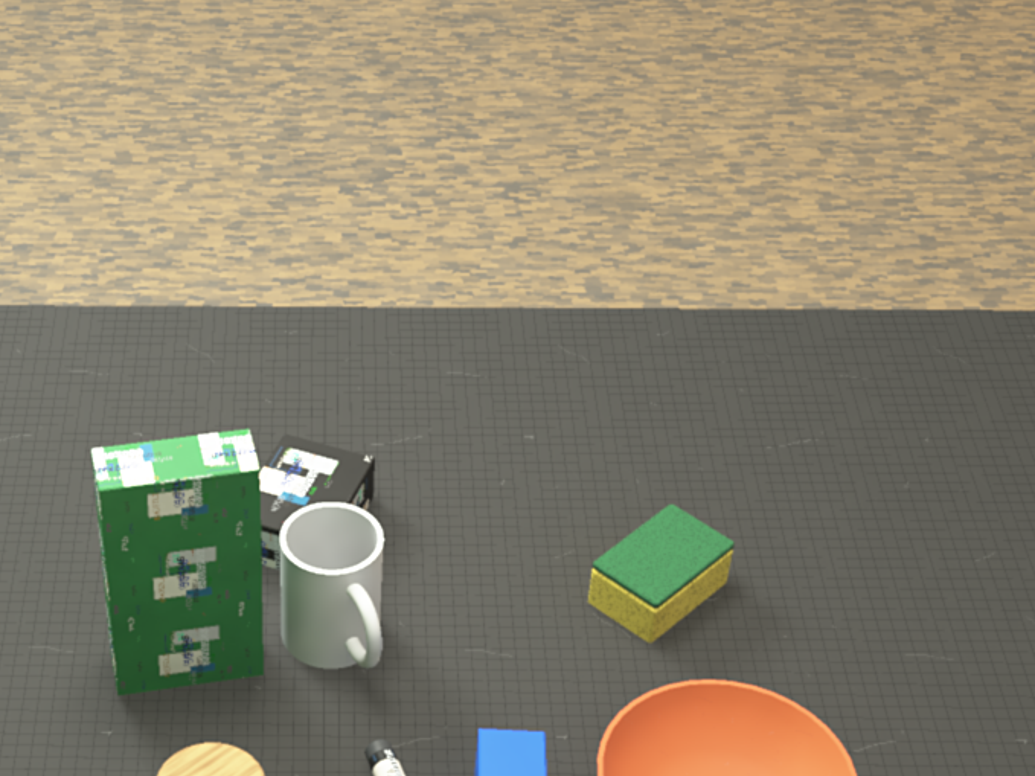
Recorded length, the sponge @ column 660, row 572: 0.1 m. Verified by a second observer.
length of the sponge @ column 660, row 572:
0.1 m
